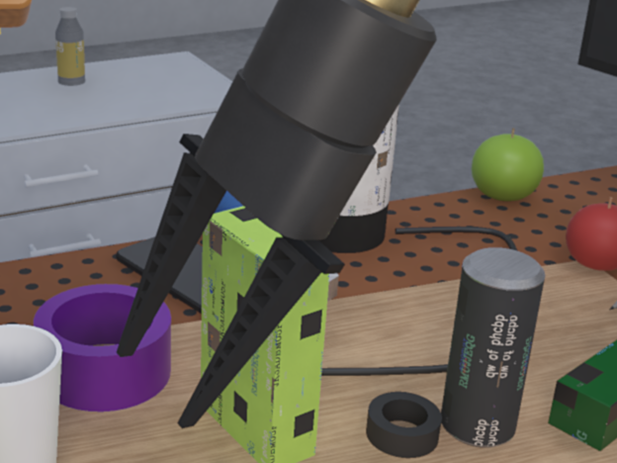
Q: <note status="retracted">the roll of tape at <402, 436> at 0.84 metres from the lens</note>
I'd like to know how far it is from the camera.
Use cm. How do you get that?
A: Physical span ≈ 5.0 cm
Endpoints: (366, 420), (439, 428)
Apparent span = √((439 - 366)² + (428 - 420)²) = 73 px
Focal length ≈ 1010 px
Distance from the camera = focal length × physical span / apparent span = 1010 × 5.0 / 73 = 69.2 cm
